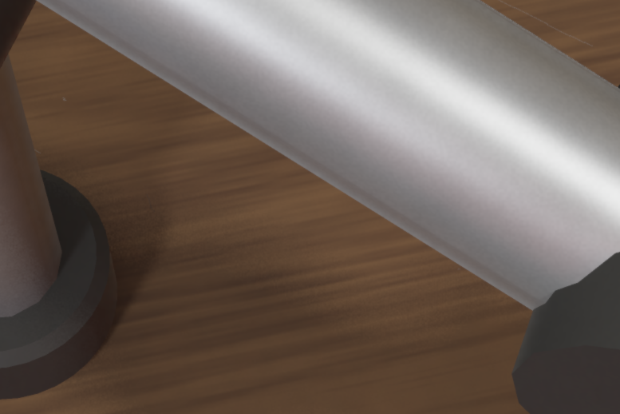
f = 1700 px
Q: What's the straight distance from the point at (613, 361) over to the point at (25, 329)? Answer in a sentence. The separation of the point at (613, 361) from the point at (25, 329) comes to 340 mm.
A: No need to estimate: it's 340 mm.
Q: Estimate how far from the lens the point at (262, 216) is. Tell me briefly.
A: 708 mm.
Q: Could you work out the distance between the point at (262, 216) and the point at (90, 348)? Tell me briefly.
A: Straight line: 94 mm.
